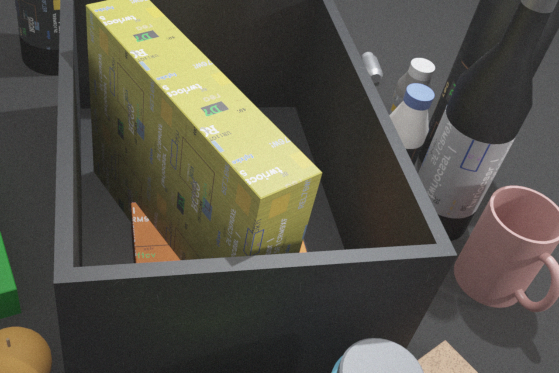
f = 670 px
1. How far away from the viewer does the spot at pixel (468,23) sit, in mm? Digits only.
1142
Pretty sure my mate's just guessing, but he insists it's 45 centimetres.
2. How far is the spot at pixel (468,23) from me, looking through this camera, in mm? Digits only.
1142
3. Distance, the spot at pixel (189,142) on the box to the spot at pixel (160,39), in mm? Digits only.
112
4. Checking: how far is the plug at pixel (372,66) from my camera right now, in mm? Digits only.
959
